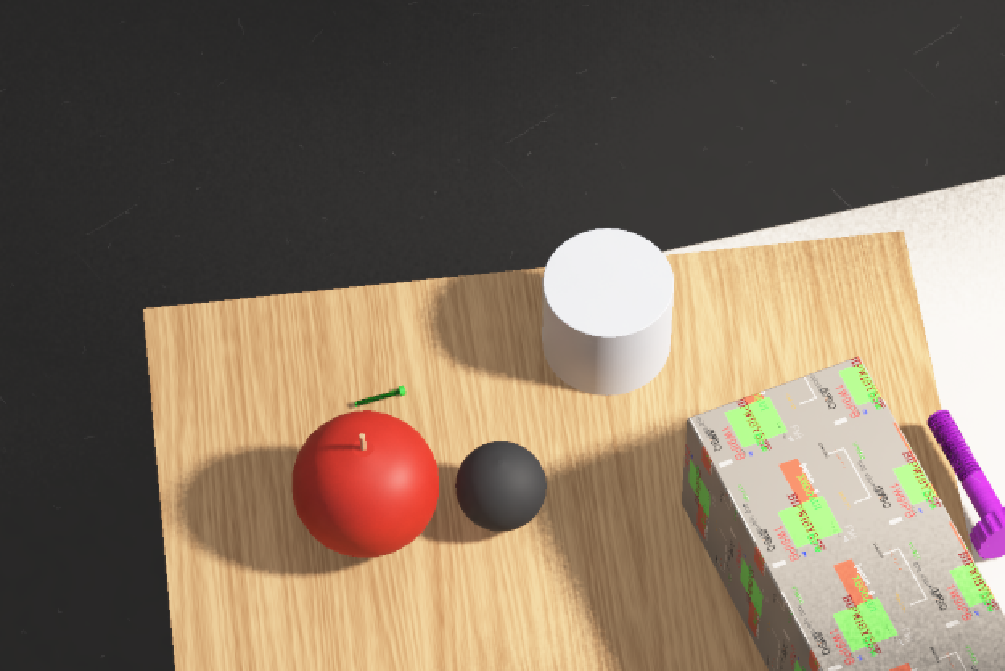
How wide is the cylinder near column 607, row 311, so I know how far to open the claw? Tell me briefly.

6 cm or so.

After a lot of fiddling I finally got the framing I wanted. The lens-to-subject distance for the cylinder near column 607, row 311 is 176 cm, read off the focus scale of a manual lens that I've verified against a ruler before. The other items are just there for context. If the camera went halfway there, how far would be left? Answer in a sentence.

That comes to 88 cm.

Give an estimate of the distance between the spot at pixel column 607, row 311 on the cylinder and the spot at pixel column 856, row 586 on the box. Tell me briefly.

19 cm

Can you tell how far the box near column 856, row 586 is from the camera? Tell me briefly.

166 cm from the camera.

